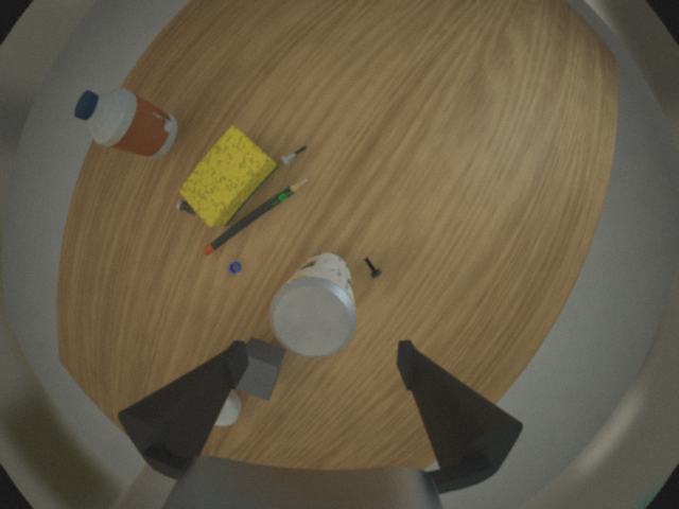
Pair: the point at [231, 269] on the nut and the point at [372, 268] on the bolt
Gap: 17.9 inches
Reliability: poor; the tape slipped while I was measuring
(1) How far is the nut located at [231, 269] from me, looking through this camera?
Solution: approximately 10.6 inches
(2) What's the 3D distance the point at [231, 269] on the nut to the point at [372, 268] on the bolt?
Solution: approximately 6.3 inches
